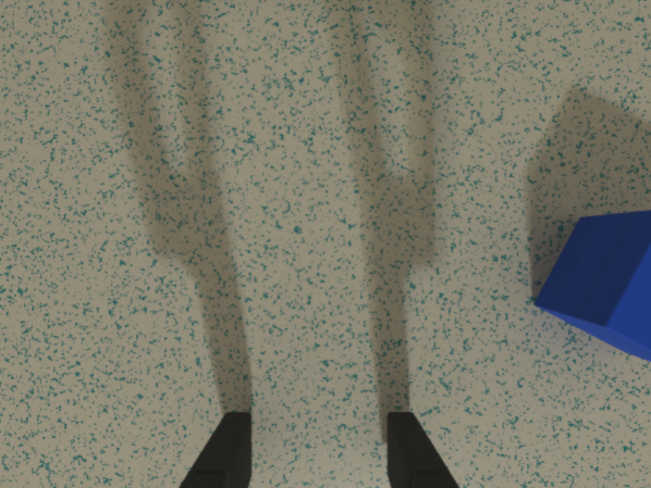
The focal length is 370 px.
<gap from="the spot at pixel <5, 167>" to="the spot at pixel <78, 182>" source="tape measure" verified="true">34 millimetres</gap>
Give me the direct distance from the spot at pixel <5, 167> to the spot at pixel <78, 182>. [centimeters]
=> 3.4 cm
